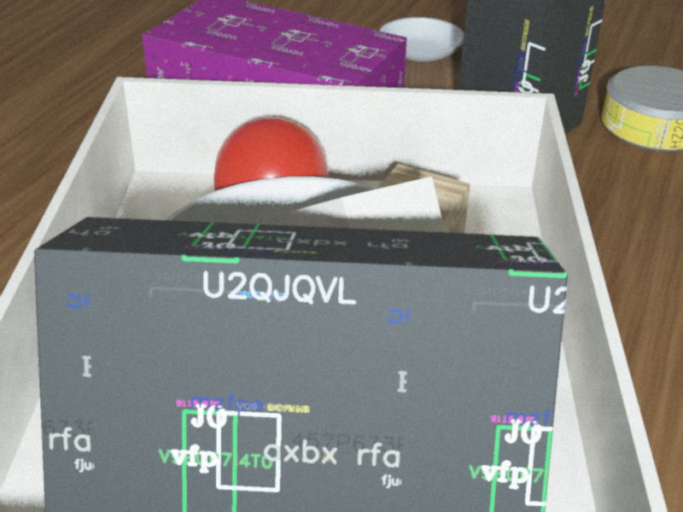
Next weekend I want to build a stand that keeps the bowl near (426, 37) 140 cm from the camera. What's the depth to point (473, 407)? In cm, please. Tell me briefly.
The camera sees point (473, 407) at a depth of 35.3 cm.

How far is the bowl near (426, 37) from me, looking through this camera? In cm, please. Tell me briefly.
The z-distance from the camera to the bowl near (426, 37) is 87.6 cm.

